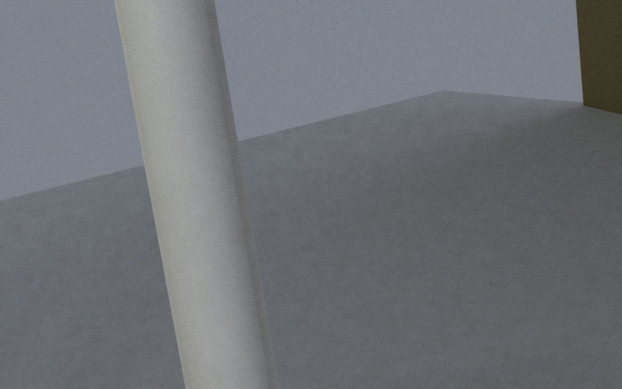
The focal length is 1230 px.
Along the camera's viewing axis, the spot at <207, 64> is 49.5 centimeters out.
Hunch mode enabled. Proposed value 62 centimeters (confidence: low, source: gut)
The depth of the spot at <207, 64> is 49.5 centimeters.
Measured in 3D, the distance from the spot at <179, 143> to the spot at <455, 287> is 315.4 centimeters.
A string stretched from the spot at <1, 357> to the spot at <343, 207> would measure 159.9 centimeters.
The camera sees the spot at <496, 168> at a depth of 496.6 centimeters.
